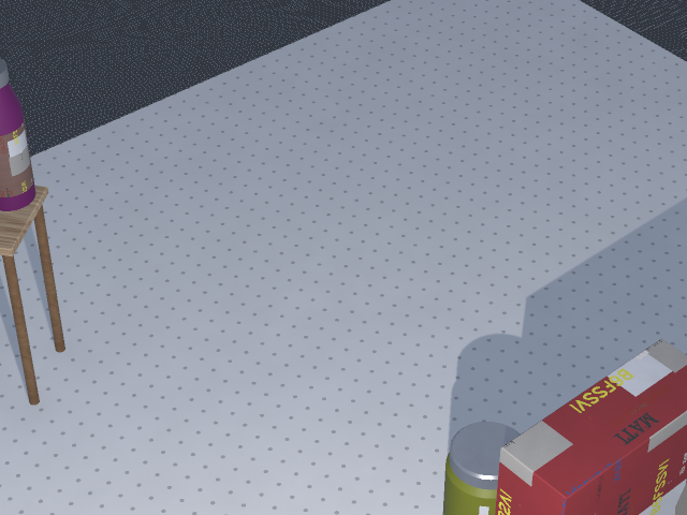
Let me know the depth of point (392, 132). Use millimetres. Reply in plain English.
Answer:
The camera is separated from point (392, 132) by 1786 mm.
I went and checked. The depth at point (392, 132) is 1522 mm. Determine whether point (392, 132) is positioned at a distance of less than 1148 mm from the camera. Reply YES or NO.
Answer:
NO
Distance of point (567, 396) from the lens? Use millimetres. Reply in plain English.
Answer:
The camera depth at point (567, 396) is 1256 mm.
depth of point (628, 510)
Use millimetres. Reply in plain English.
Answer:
The camera depth at point (628, 510) is 1003 mm.
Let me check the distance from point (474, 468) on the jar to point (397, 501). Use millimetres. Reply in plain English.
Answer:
In the real scene, point (474, 468) on the jar and point (397, 501) are separated by 155 mm, point to point.
